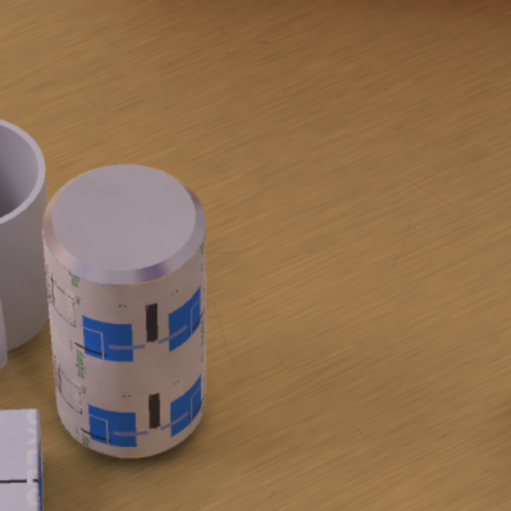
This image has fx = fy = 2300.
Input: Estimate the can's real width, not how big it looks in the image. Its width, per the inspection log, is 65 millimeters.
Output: 65 millimeters
